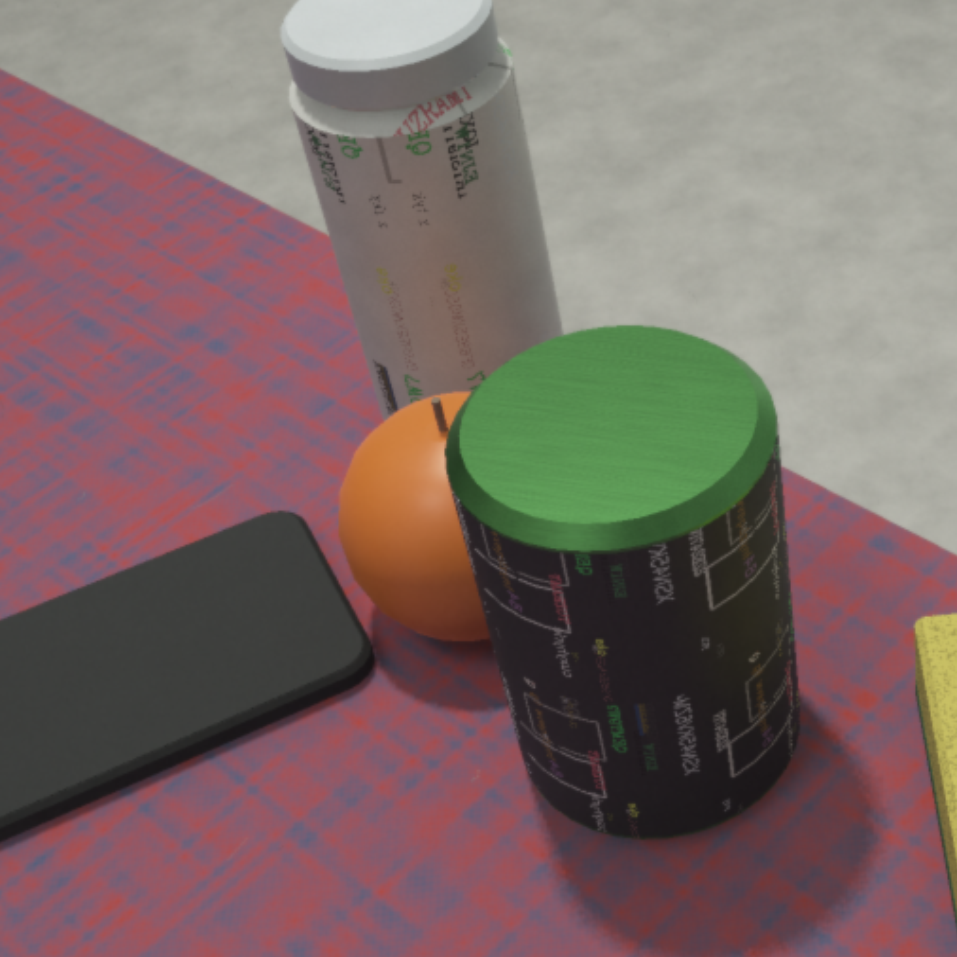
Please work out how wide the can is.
That'd be about 7 centimetres.
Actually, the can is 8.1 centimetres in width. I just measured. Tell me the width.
8.1 centimetres
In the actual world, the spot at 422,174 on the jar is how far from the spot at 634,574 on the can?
Straight line: 18.5 centimetres.
